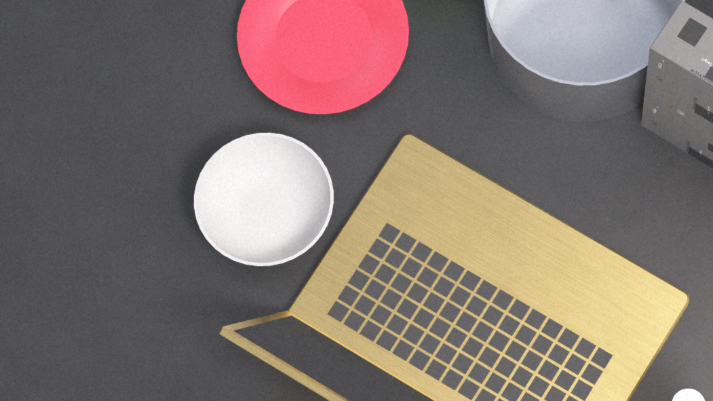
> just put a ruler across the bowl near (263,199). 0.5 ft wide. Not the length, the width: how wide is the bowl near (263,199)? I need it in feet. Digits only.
0.5
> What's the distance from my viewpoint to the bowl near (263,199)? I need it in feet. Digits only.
10.1
